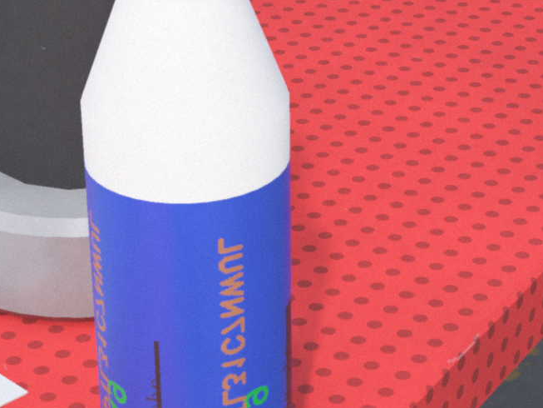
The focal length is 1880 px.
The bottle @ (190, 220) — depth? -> 17 inches
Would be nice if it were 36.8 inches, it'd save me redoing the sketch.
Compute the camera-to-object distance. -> 17 inches
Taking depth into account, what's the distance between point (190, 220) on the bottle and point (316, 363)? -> 4.7 inches
